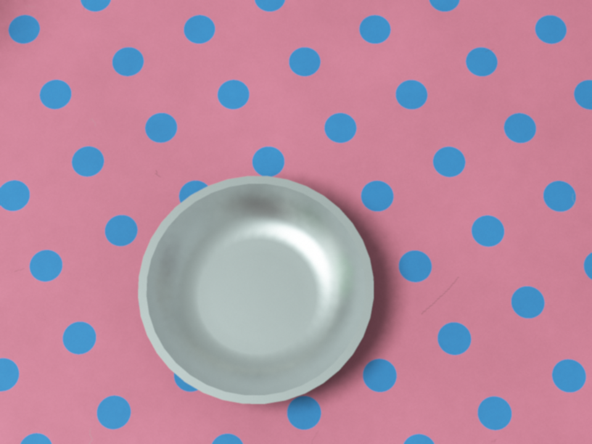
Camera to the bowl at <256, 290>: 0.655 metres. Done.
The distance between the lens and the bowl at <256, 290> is 0.655 metres.
